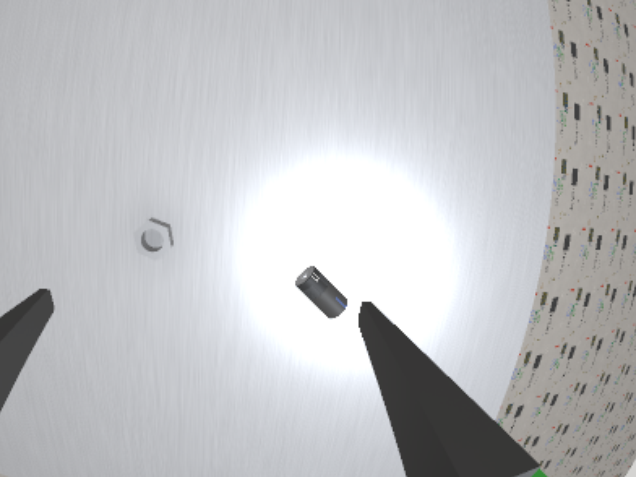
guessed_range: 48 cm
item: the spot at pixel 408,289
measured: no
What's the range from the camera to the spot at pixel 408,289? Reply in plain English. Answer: 39.8 cm, roughly.
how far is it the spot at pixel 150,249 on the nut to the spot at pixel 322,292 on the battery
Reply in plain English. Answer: Just about 16.2 cm.
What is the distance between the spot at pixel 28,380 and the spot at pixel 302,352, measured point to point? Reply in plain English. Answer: 31.7 cm or so.
